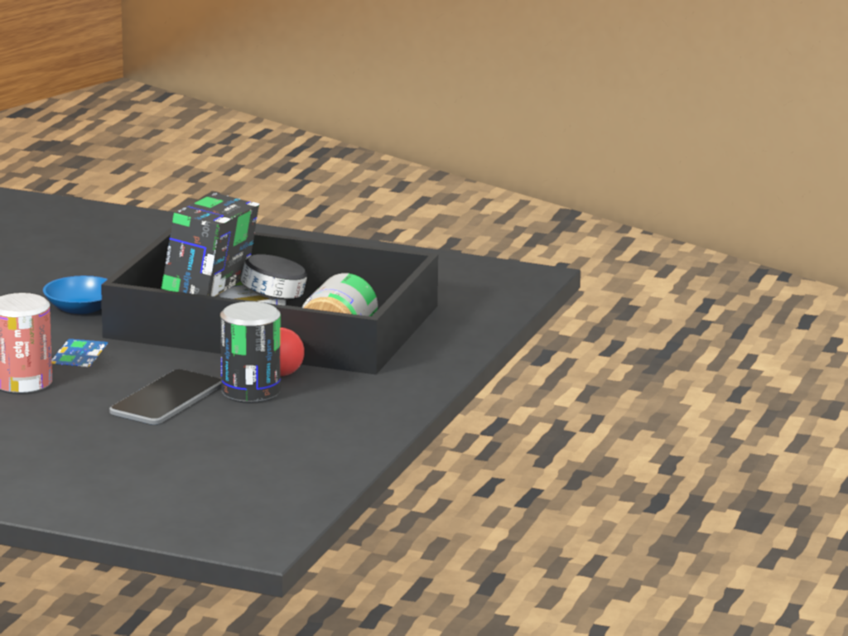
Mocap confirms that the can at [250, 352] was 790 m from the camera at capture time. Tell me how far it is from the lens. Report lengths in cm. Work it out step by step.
790 m can't be right, so I'll go by the picture.
Actual span ≈ 12.5 cm
Edges: (250, 302), (250, 402)
Apparent span = 402 - 302 = 100 px
Focal length ≈ 2900 px
Depth = focal length · actual span / apparent span = 2900 · 12.5 / 100 = 362.5 cm
